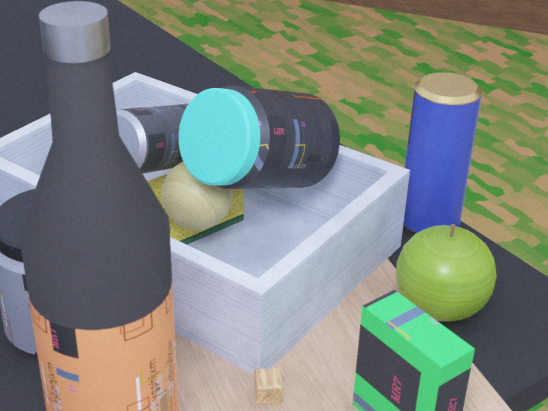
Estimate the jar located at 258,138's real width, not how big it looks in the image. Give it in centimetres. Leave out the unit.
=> 7.4
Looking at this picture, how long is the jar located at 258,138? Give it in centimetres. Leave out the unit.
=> 12.9
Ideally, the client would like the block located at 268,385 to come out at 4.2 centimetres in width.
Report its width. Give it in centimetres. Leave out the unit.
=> 1.9
